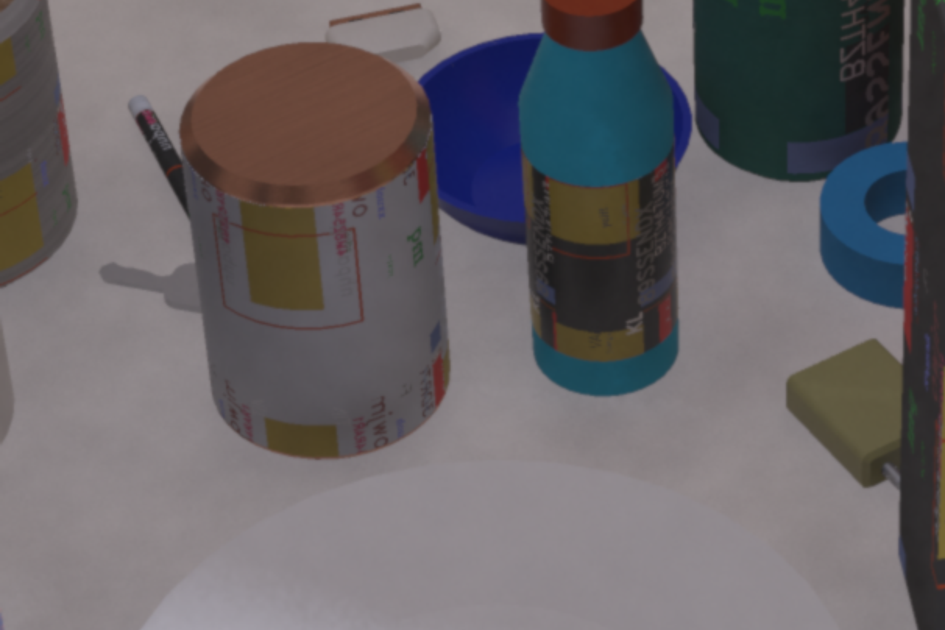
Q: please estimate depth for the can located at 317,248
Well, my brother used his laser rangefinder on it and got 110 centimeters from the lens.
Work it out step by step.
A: Depth = 110.0 cm (given)
No estimate is needed, so the answer is 110.0 cm.
